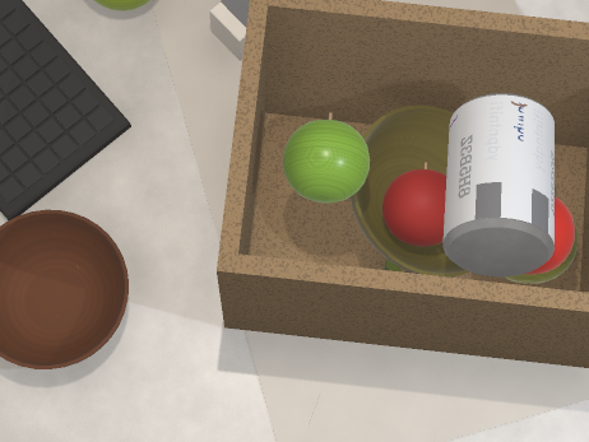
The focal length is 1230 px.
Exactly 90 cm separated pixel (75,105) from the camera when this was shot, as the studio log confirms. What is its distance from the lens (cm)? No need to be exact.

90 cm

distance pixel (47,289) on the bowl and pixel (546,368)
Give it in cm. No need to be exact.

approximately 36 cm

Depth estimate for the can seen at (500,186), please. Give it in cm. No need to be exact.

approximately 71 cm

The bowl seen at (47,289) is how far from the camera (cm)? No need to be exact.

approximately 88 cm

